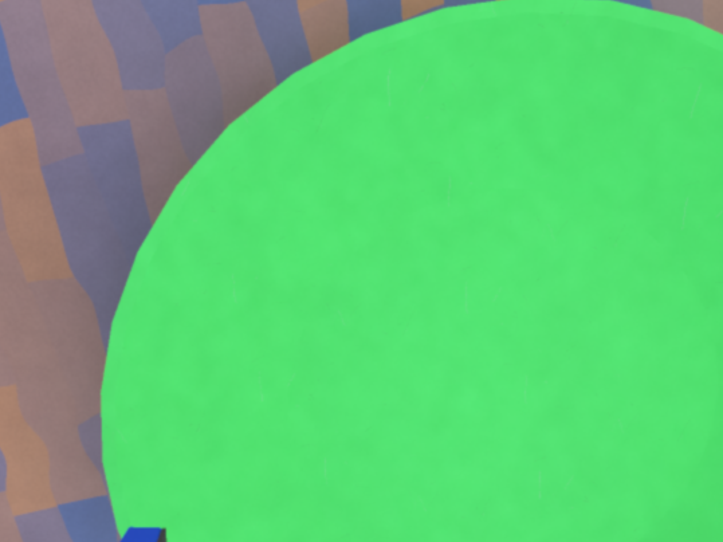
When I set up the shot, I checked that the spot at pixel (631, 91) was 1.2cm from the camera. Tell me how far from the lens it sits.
I think there's been a mix-up: it looks like 18.3cm, not 1.2cm.
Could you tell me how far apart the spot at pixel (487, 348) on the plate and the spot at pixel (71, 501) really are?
11.1cm.
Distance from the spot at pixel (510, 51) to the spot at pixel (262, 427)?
10.3cm.
